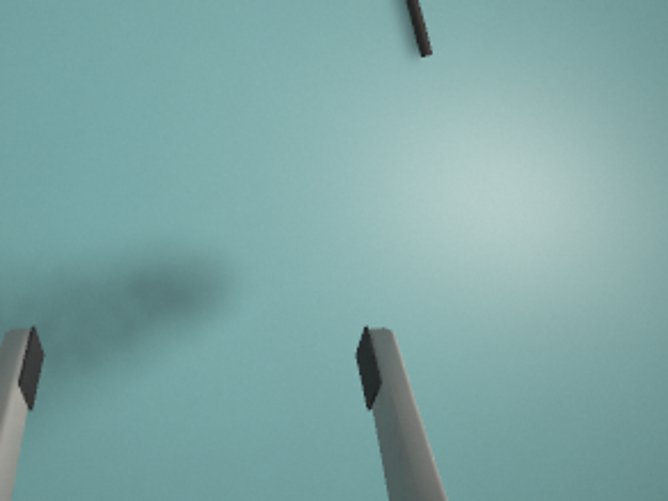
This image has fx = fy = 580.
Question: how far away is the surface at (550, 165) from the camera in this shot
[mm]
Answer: 171

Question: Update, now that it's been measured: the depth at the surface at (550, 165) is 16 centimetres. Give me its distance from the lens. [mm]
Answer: 160

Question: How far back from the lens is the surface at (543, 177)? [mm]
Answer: 160

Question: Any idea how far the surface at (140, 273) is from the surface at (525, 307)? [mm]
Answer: 111

